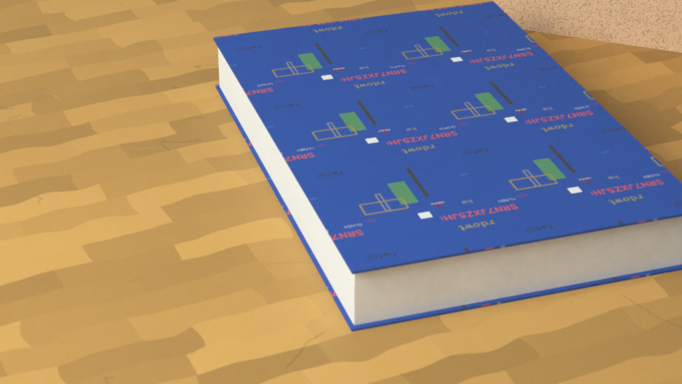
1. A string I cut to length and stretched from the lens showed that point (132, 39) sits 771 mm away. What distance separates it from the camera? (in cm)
That's 77.1 cm.
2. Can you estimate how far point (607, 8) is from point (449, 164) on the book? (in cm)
20.2 cm
